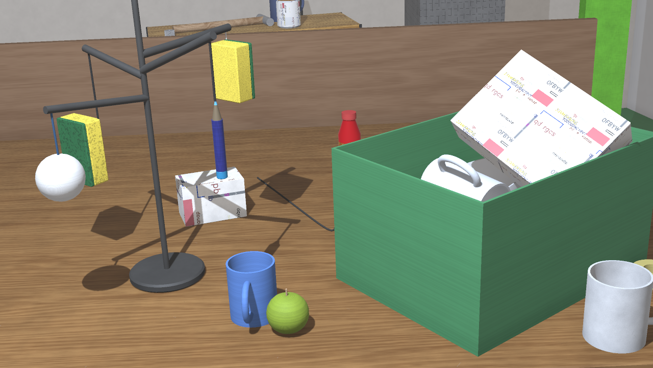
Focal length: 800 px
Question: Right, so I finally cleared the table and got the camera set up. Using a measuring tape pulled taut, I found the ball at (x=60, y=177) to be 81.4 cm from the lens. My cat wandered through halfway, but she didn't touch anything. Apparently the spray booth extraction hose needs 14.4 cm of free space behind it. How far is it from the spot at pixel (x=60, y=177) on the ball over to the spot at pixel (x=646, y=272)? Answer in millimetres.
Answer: I get 598 millimetres.

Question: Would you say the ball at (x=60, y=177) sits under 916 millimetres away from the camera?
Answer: yes

